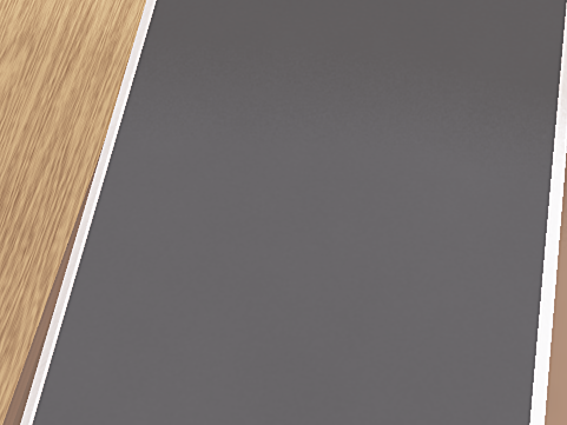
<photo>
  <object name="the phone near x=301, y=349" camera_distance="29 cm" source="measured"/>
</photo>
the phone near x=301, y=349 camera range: 29 cm
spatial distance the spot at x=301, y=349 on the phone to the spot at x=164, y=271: 3 cm
